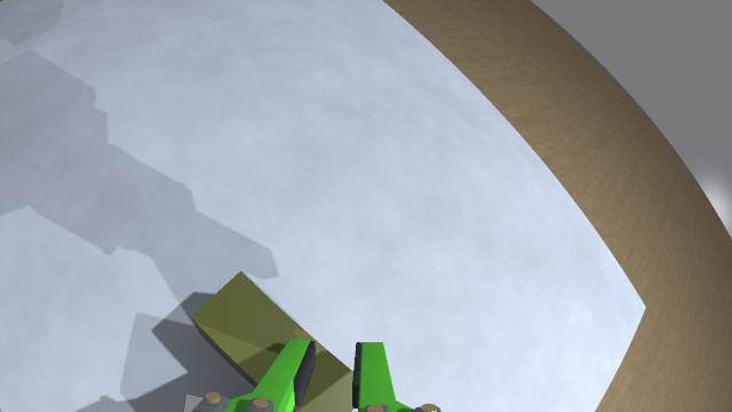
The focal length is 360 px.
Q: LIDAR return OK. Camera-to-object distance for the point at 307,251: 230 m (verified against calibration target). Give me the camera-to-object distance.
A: Roughly 229 mm. The 230 m figure must have the wrong number or unit.
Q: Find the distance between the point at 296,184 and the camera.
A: ~254 mm.
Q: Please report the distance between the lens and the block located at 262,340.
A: ~152 mm.
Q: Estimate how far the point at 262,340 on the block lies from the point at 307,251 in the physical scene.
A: ~84 mm.
